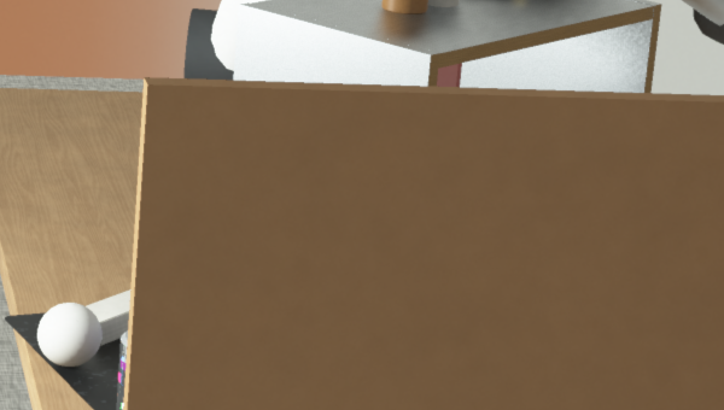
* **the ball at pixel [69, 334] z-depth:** 8.9 ft
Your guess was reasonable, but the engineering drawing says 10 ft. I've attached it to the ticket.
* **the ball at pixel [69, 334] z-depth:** 10 ft
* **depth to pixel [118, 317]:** 10.4 ft
